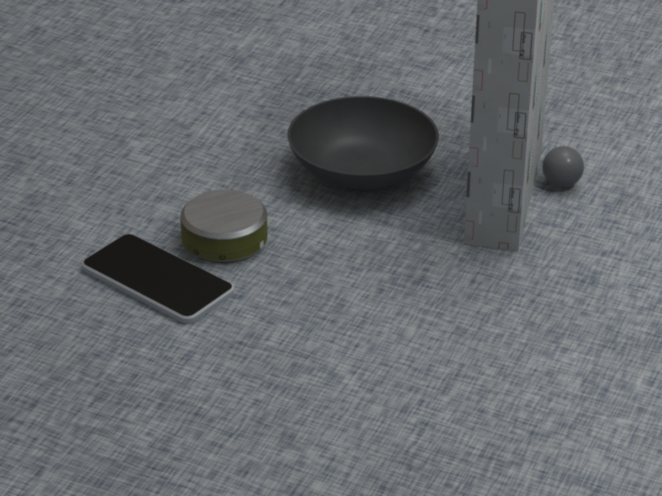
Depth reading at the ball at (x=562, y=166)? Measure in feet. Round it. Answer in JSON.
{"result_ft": 6}
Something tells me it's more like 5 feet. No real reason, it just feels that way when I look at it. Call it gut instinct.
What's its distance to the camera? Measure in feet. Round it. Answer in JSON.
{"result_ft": 6}
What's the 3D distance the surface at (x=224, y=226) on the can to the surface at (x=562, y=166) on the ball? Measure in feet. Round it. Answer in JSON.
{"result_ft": 1}
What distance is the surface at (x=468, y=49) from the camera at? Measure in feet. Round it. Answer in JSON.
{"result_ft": 7}
